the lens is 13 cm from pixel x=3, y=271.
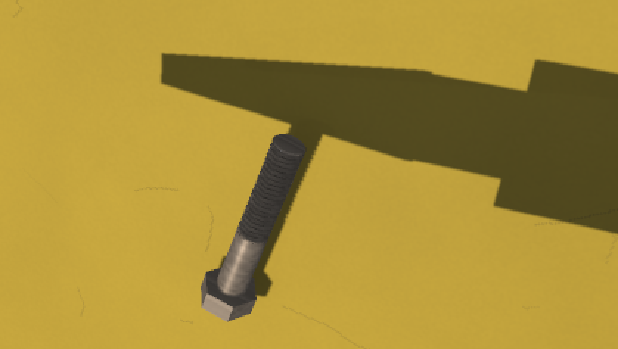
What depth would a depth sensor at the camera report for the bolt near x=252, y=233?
10 cm.

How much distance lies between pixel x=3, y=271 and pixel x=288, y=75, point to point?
7.1 cm

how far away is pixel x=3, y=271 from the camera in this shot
The depth is 13 cm.

